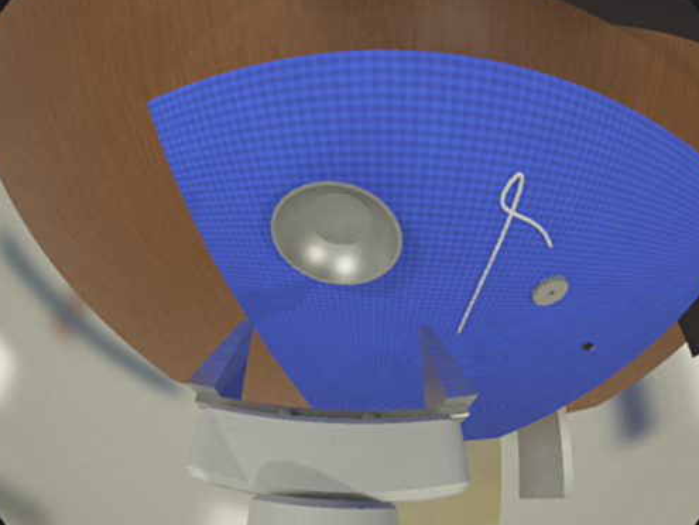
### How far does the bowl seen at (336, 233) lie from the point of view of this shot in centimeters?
about 25.6 cm

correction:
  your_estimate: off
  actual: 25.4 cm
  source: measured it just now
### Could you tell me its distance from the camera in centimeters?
25.4 cm

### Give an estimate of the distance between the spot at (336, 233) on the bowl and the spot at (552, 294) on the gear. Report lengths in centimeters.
about 27.4 cm

